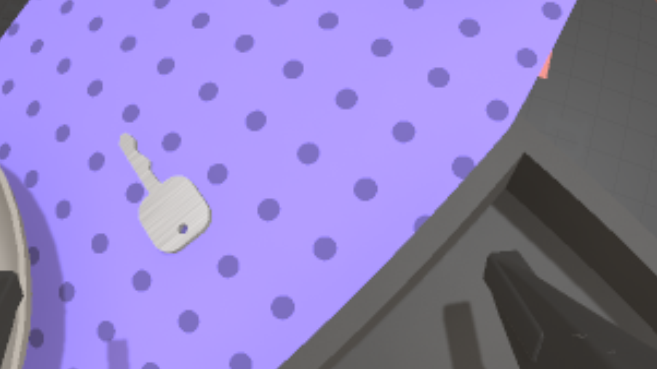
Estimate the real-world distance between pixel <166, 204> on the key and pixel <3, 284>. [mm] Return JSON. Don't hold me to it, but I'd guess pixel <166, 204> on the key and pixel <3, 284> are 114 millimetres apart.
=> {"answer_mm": 100}
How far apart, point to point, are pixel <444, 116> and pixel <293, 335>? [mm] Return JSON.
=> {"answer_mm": 94}
